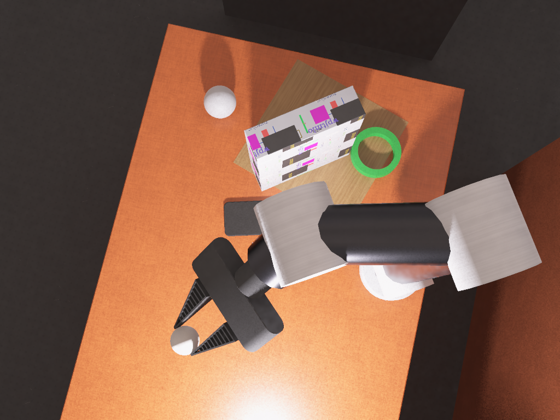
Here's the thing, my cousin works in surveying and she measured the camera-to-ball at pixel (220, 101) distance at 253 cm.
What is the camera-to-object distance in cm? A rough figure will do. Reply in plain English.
That's 253 cm.
